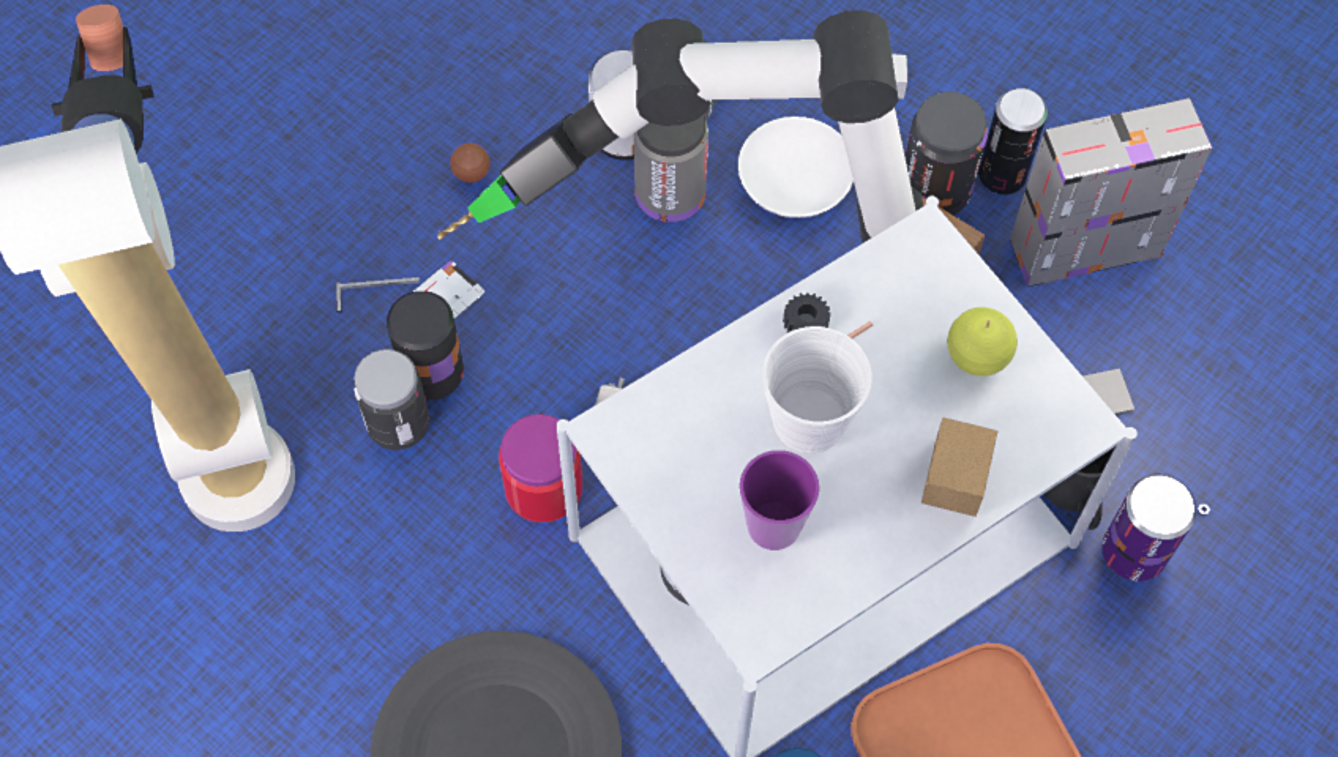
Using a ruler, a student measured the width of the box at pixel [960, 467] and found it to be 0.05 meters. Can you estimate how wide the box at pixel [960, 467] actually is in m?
0.05 meters.
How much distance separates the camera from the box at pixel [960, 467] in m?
About 1.7 meters.
